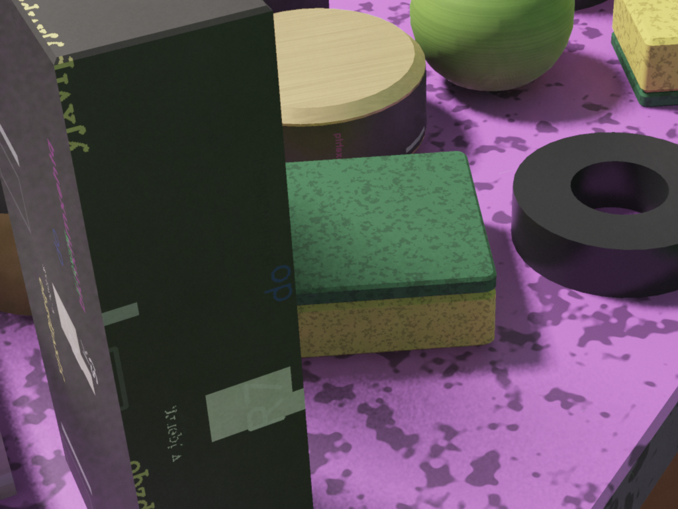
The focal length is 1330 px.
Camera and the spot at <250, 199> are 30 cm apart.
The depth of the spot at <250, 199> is 30 cm.
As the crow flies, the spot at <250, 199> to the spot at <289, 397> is 6.3 cm.
